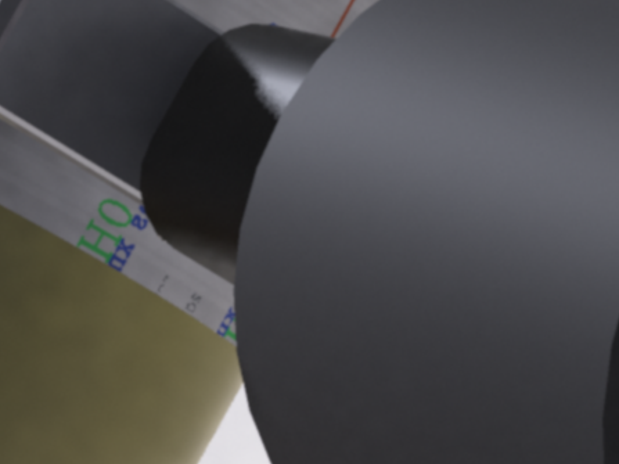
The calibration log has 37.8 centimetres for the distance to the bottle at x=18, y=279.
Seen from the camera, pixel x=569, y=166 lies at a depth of 27.4 centimetres.
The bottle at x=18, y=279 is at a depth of 37.8 centimetres.
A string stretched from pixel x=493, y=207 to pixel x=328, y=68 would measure 3.3 centimetres.
